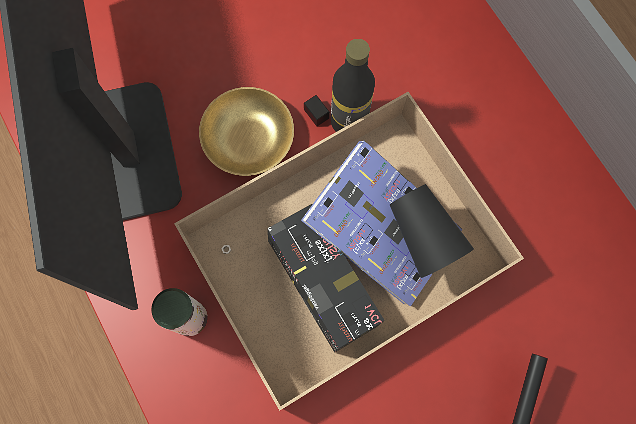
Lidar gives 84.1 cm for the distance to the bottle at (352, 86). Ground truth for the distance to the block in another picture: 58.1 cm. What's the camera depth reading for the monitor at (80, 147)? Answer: about 76.1 cm
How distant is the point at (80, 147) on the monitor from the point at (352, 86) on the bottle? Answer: about 34 cm
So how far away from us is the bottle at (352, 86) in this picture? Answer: 84.1 cm
